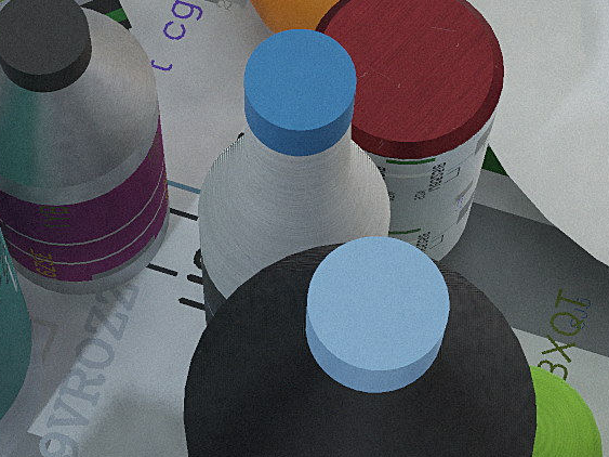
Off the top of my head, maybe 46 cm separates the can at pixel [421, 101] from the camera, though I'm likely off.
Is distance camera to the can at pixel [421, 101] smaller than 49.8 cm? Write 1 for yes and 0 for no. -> 0
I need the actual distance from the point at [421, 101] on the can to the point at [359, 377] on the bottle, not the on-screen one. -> roughly 23.9 cm
